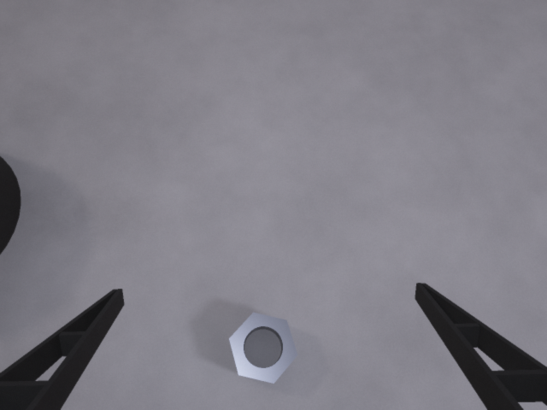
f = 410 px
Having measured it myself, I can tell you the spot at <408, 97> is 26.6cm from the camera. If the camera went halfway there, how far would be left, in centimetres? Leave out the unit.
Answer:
13.3
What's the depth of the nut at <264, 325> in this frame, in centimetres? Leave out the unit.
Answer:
19.4
